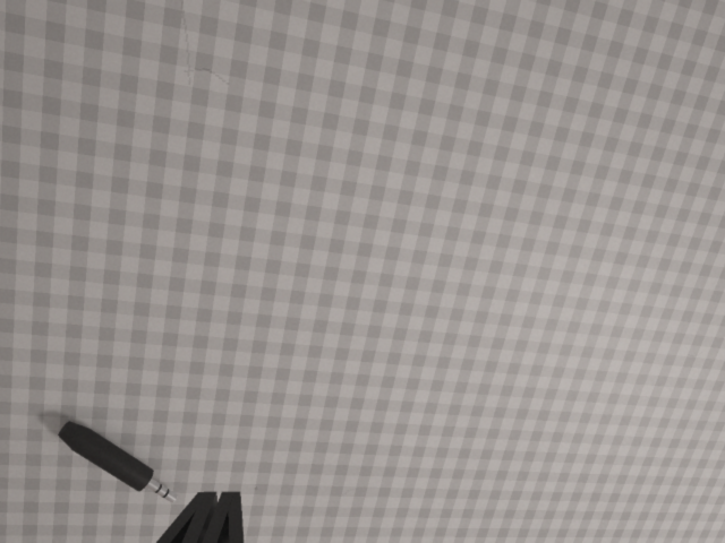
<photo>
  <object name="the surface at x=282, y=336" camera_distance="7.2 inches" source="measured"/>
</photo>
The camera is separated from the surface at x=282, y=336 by 7.2 inches.
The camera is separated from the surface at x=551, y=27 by 6.7 inches.
